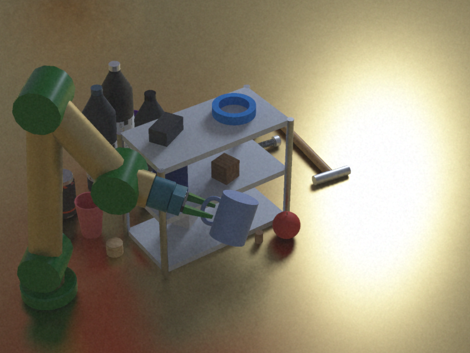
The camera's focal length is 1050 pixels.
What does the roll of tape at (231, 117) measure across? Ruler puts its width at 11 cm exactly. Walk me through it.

Physical size: about 11.0 cm (given)
No estimate is needed, so the answer is 11.0 cm.
